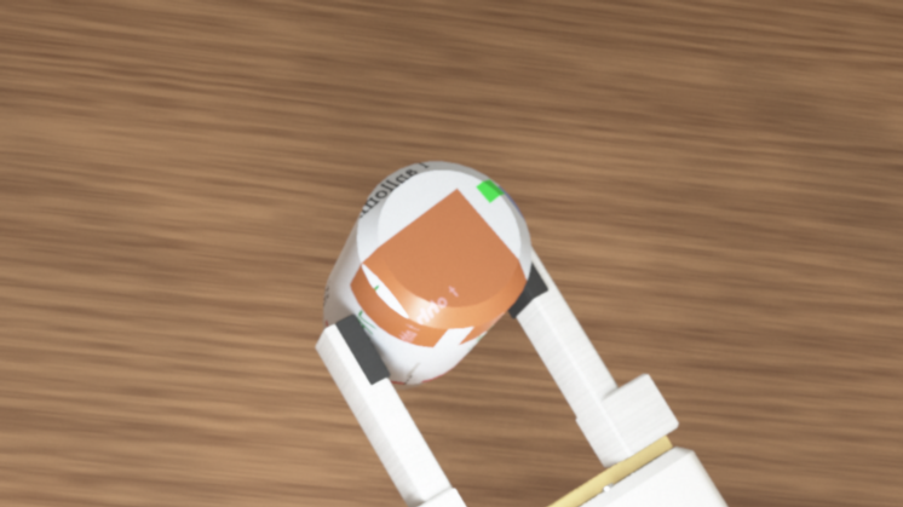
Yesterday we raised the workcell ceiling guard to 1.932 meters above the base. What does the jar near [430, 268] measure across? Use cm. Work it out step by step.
Depth ≈ 44.8 cm
Endpoints: (359, 214), (492, 325)
Size in the image = √((492 − 359)² + (325 − 214)²) = 173 px
Focal length ≈ 1310 px
True size = depth × size in the image ÷ focal length = 44.8 × 173 ÷ 1310 = 5.9 cm
